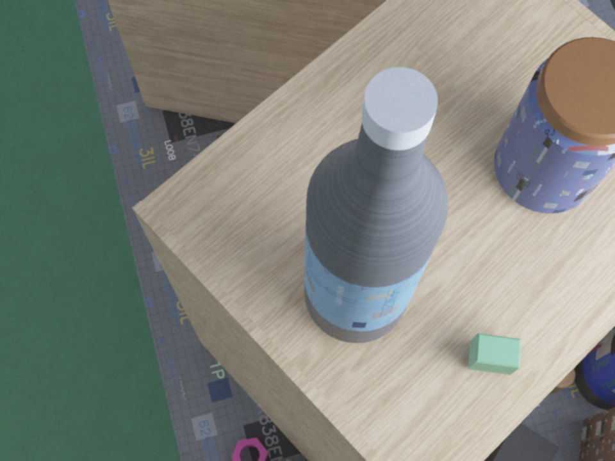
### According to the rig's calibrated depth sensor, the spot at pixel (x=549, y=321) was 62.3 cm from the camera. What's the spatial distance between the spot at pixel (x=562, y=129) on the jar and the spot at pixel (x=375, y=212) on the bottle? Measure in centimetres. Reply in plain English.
It comes to 18.3 cm.

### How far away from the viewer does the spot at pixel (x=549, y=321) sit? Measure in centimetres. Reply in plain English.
62.3 cm, as you mentioned.

